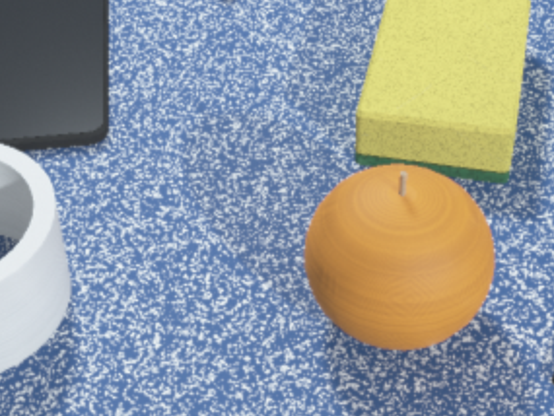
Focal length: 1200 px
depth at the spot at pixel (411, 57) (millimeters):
563
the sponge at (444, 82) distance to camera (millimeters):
549
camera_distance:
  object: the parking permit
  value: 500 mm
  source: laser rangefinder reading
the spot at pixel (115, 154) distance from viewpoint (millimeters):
565
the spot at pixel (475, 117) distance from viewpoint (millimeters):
531
